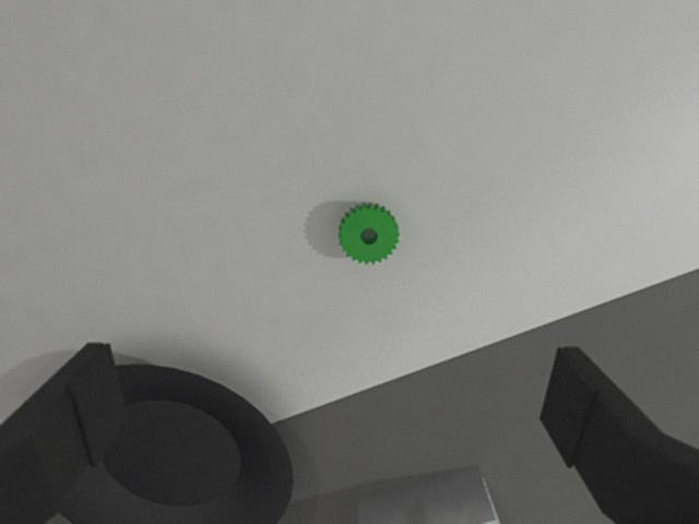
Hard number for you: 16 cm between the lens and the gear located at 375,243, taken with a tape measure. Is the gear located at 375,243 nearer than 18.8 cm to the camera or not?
yep
